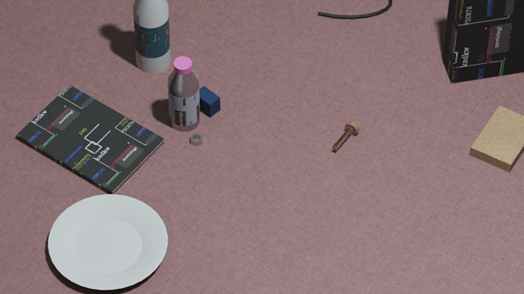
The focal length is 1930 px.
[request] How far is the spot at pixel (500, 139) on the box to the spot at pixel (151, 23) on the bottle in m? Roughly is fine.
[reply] 0.6m.
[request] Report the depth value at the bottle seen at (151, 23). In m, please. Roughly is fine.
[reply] 3.3m.
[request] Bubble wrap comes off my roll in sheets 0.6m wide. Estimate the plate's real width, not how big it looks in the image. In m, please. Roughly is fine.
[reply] 0.2m.
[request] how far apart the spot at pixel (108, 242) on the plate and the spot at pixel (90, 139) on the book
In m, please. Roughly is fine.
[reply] 0.2m.
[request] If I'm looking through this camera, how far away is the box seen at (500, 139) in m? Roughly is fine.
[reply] 3.2m.
